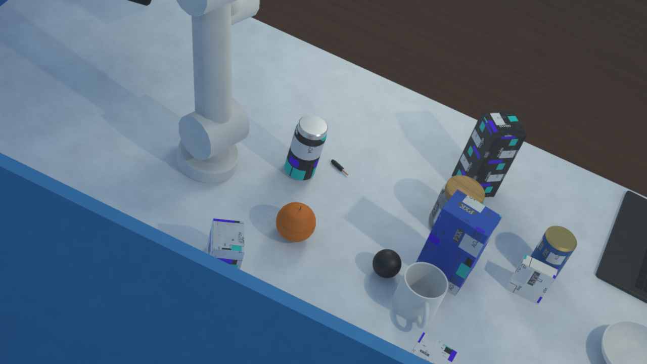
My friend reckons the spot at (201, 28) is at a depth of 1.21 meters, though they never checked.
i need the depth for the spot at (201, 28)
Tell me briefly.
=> Around 1.78 meters.
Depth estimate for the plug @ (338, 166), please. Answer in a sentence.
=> The camera is 2.09 meters from the plug @ (338, 166).
